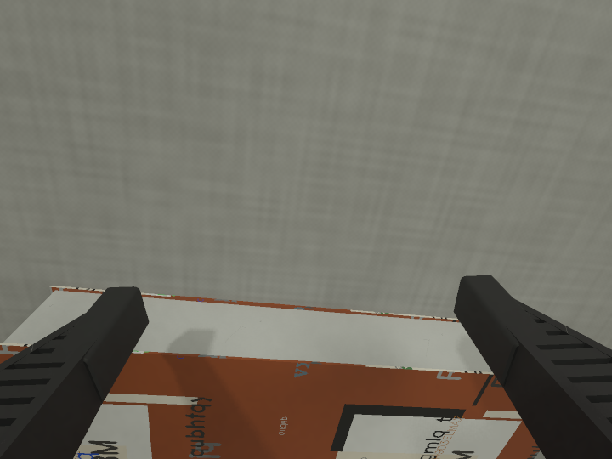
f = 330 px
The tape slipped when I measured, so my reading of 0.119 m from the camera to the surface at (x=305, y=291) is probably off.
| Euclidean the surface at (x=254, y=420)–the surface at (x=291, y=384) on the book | 0.025 m |
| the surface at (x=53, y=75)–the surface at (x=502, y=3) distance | 0.142 m |
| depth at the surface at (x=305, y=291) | 0.148 m |
